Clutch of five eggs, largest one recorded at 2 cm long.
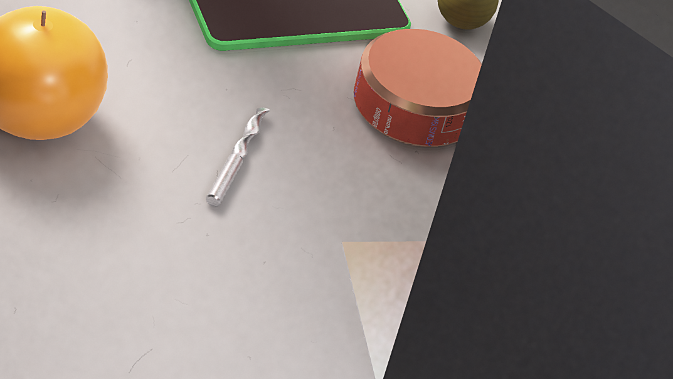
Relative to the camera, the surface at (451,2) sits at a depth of 116 cm.
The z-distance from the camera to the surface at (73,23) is 101 cm.
